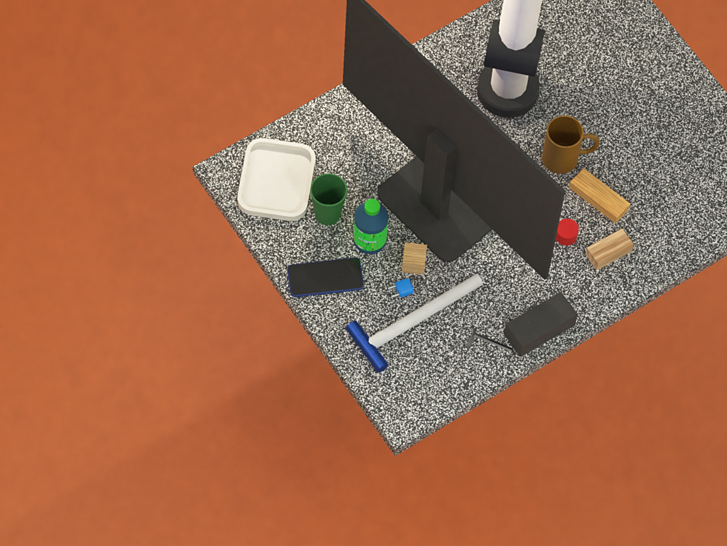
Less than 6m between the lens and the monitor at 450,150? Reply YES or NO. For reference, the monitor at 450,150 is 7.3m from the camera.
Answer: NO
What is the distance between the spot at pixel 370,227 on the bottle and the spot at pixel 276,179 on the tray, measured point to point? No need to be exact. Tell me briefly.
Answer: Straight line: 0.4m.
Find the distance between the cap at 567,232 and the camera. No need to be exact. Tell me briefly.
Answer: The camera is 7.6m from the cap at 567,232.
